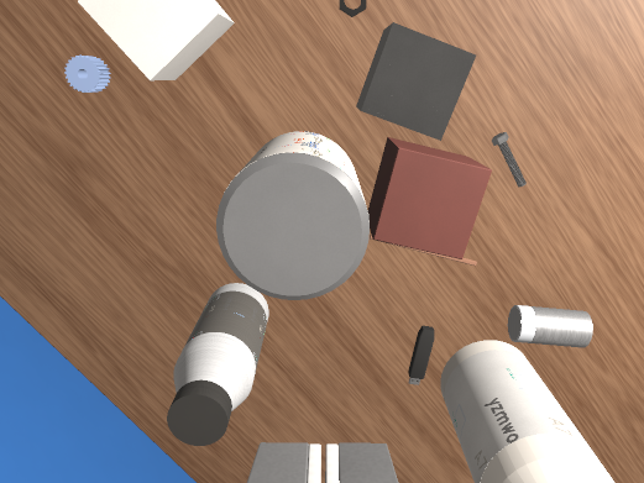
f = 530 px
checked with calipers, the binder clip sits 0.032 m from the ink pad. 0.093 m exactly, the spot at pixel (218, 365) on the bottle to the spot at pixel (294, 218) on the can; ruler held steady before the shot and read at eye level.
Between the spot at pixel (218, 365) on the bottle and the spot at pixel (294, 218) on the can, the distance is 0.093 m.
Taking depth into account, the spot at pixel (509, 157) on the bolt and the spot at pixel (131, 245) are 0.262 m apart.
